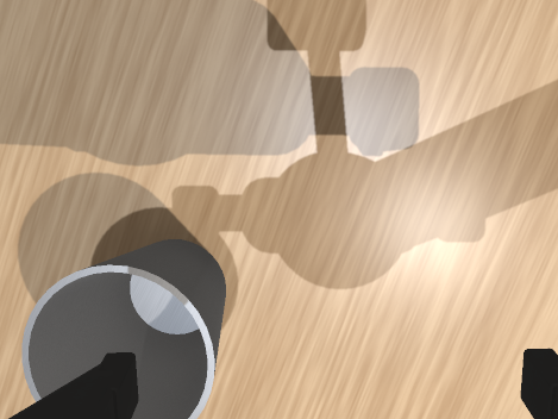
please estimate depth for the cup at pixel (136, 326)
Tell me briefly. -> I'd say 14 inches.
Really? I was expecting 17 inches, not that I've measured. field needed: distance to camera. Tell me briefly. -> Maybe 14 inches.
